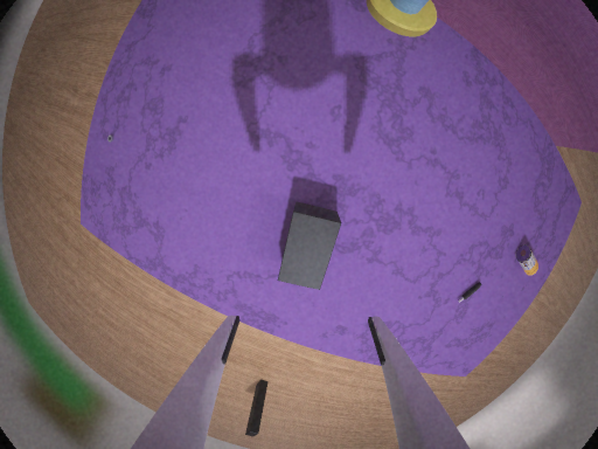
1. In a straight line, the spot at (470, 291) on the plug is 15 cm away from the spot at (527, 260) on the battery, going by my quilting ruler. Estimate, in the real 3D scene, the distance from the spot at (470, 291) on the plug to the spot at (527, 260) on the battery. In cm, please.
15 cm
